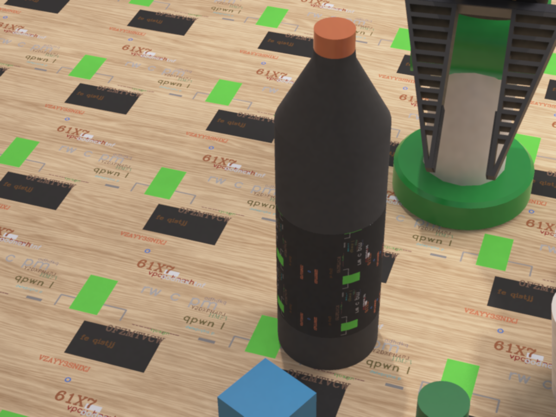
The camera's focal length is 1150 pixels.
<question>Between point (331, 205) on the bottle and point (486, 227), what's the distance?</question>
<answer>29.7 cm</answer>
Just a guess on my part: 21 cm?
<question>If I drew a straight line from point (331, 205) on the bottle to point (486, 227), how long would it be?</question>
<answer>29.7 cm</answer>
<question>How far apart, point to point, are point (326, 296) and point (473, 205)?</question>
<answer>23.5 cm</answer>
